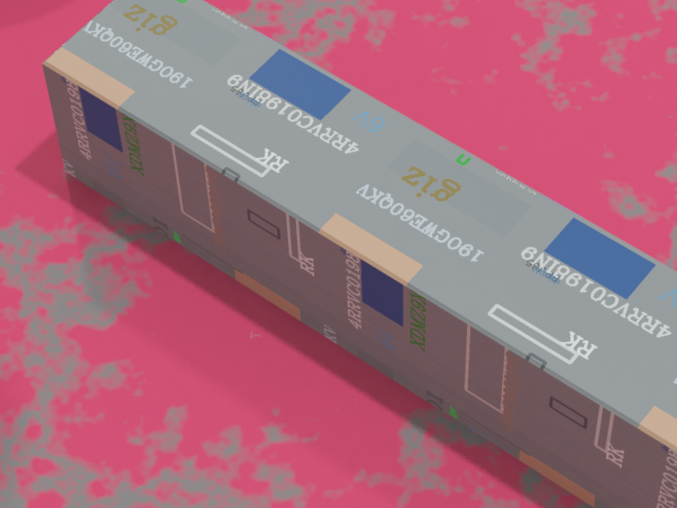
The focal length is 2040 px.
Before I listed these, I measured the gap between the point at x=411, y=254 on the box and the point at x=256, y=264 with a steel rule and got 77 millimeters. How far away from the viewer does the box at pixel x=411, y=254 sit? approx. 686 millimeters
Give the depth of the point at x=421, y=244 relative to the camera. approx. 688 millimeters
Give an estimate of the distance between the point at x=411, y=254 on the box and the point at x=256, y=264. 77 millimeters
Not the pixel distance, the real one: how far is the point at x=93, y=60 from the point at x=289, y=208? approx. 100 millimeters
